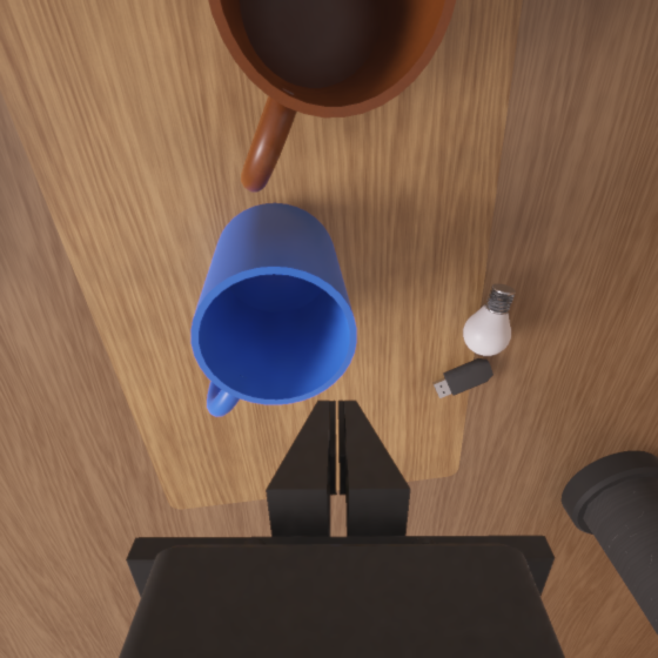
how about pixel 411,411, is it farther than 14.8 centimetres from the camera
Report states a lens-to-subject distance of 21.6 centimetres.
Yes.

